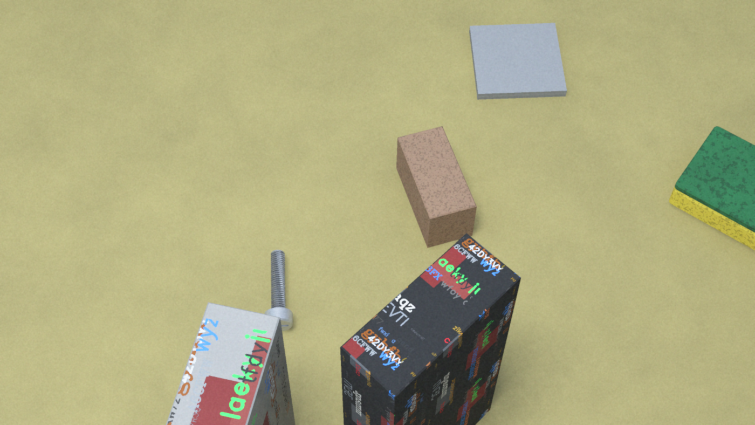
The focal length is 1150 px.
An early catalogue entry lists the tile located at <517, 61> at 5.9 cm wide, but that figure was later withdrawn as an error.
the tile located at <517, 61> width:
6.8 cm.
